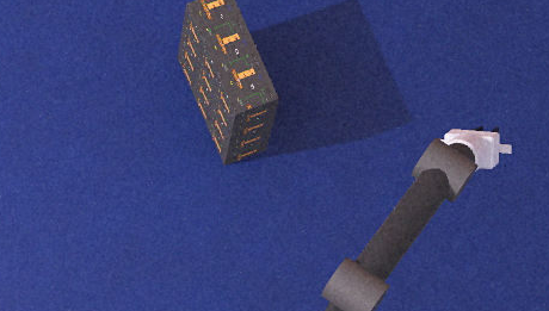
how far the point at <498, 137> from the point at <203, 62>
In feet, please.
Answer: 1.5
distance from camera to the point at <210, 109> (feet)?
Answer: 15.6
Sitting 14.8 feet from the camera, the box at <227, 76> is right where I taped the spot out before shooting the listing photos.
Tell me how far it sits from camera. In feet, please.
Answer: 14.8
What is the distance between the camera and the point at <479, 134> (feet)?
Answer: 14.2
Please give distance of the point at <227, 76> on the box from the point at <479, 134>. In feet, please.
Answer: 1.2
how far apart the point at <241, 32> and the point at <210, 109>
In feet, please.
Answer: 0.5
